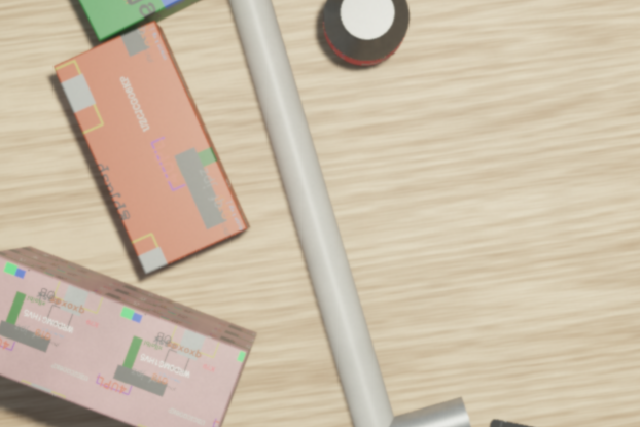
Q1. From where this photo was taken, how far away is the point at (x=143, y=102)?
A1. 1.65m.

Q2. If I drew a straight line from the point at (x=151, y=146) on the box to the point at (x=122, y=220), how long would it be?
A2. 0.05m.

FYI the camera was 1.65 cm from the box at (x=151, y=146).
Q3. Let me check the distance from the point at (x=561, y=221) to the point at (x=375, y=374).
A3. 0.15m.

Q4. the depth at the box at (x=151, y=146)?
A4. That 1.65 cm doesn't fit this picture. I'd estimate 1.65m.

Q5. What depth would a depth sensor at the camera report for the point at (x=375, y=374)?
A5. 1.7m.

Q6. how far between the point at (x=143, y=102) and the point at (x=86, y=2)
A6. 0.07m.

